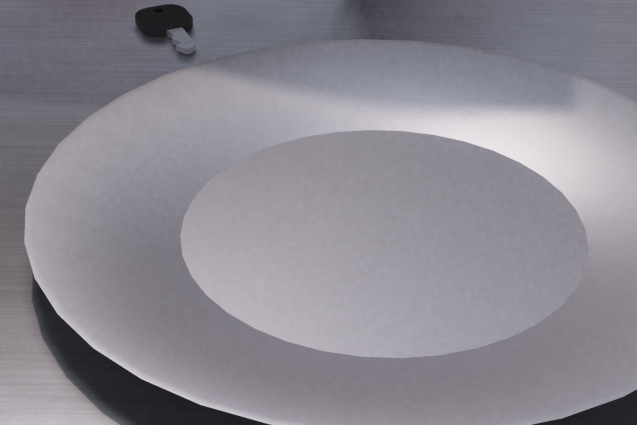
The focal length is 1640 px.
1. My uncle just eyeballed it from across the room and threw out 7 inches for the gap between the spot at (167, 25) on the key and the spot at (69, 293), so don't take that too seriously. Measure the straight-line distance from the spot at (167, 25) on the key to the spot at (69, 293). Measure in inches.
8
